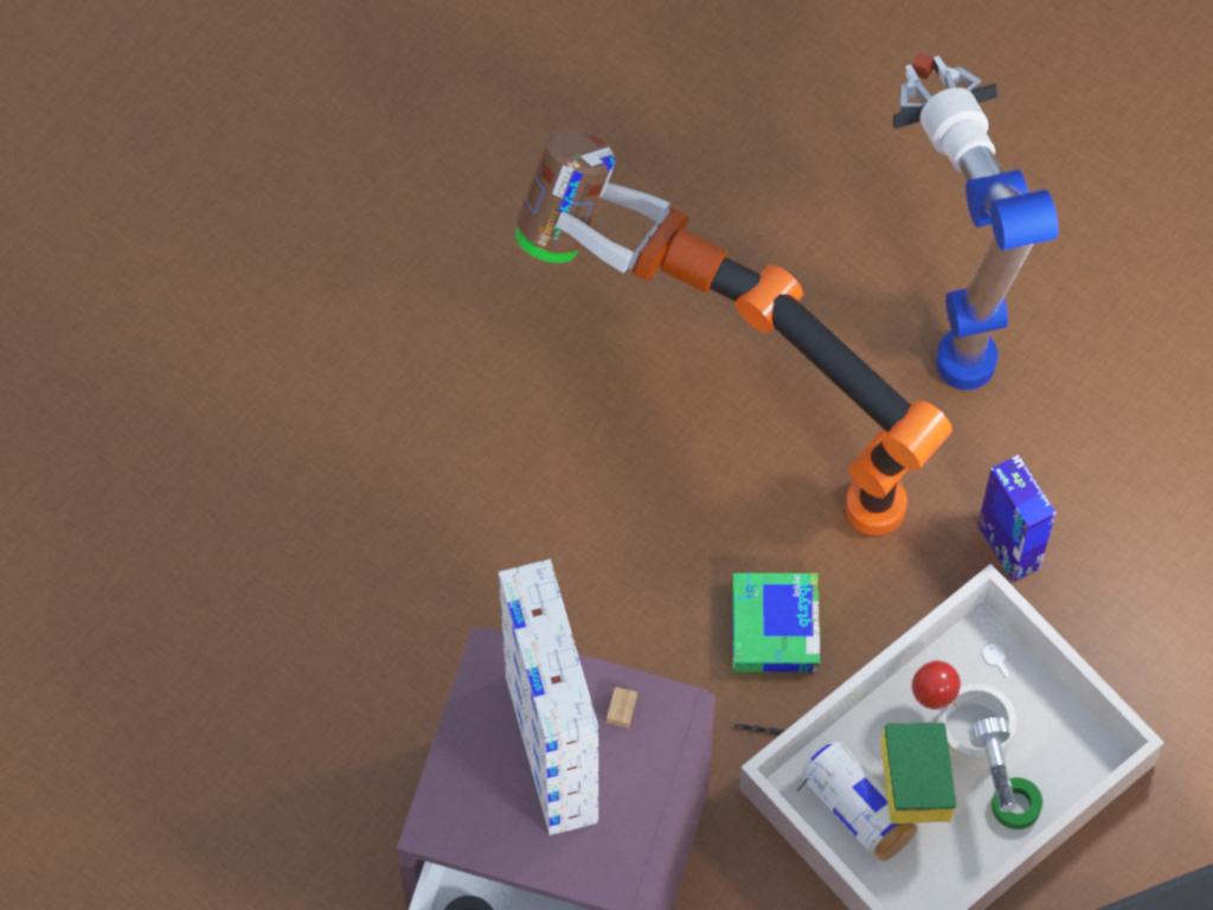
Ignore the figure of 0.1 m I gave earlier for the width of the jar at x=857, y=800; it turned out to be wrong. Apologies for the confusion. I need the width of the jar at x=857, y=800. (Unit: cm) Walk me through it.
Depth ≈ 428.0 cm
Endpoints: (840, 818), (878, 783)
Apparent size = √((878 - 840)² + (818 - 783)²) = 52 px
Focal length ≈ 3640 px
Physical size = depth × apparent size / focal length = 428.0 × 52 / 3640 = 6.1 cm
